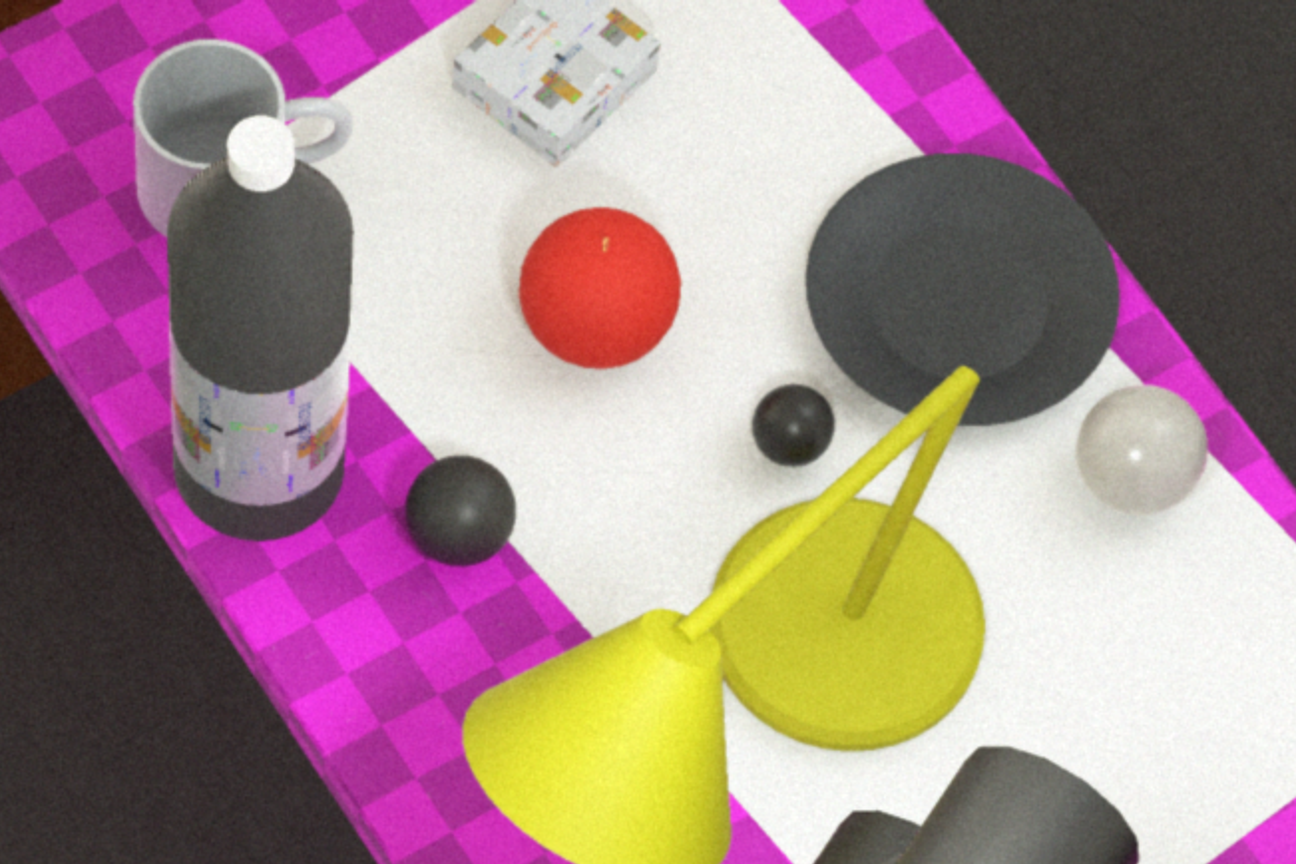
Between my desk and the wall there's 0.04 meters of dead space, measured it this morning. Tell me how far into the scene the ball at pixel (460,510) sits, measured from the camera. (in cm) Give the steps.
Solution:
Real size: about 5.7 cm
Edges: (421, 550), (501, 470)
Size in the image = sqrt((501 - 421)^2 + (550 - 470)^2) = 113 px
Focal length: about 4950 px
Depth = focal length * real size / size in the image = 4950 * 5.7 / 113 = 249.7 cm
